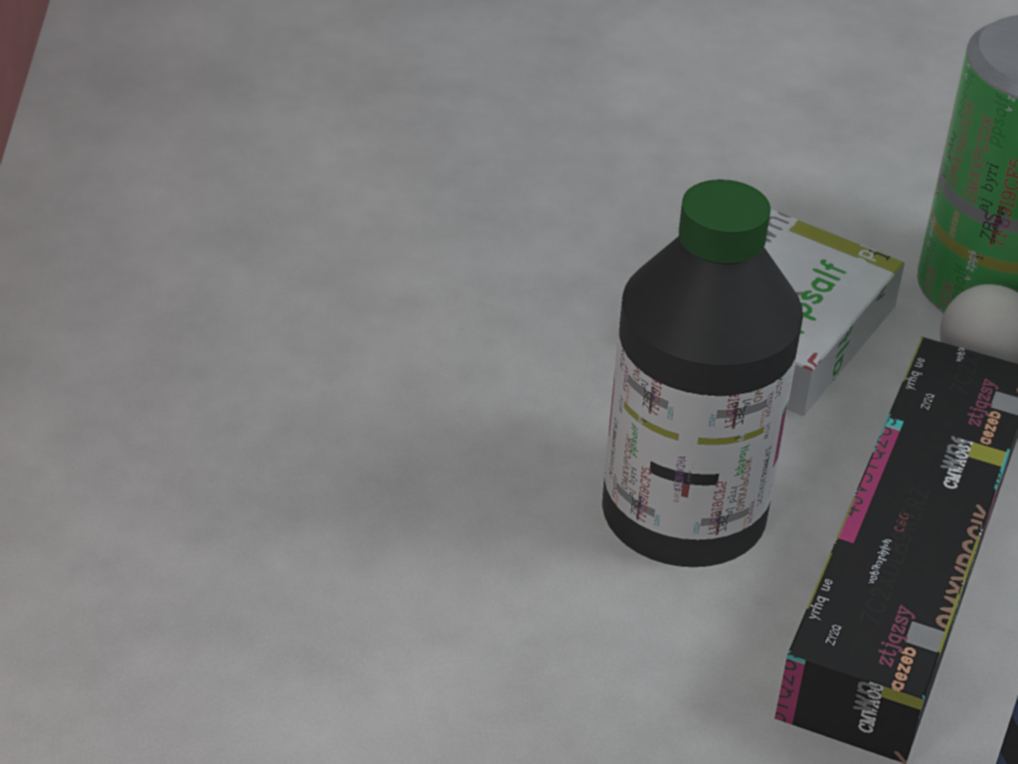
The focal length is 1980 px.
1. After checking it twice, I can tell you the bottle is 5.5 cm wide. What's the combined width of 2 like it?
11 cm
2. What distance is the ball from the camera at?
70.7 cm
